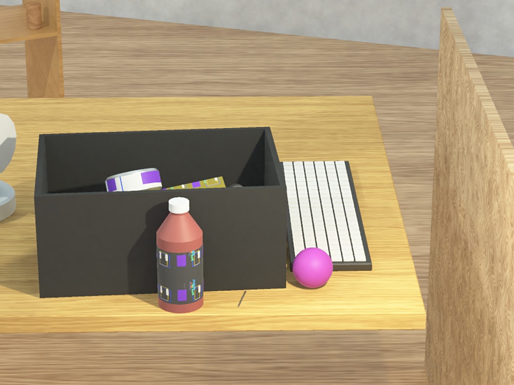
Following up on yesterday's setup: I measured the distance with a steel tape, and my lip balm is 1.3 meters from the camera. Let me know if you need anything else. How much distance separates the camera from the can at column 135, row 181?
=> It's roughly 2.53 meters from the lens.
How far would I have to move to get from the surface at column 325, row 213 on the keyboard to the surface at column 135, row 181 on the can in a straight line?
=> It's about 0.39 meters.
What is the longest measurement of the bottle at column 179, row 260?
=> Estimated 0.18 meters.
